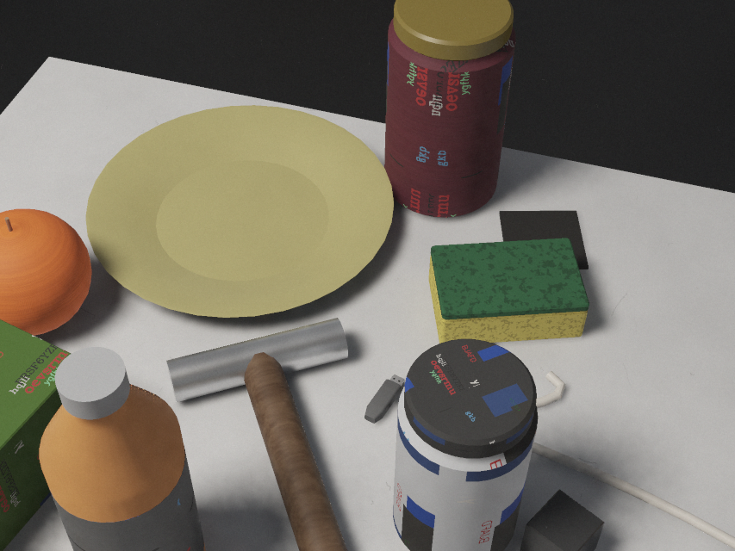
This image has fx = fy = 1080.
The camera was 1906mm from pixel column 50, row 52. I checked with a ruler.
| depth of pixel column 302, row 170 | 681mm |
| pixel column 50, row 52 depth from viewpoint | 1906mm |
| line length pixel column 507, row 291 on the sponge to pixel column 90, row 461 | 259mm |
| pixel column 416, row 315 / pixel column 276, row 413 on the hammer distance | 112mm |
